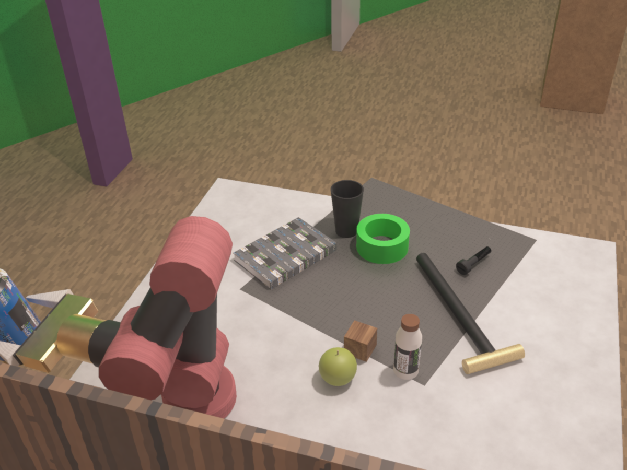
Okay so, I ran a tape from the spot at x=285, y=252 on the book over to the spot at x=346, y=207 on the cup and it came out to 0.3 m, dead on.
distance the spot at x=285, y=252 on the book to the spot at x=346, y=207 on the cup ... 0.3 m
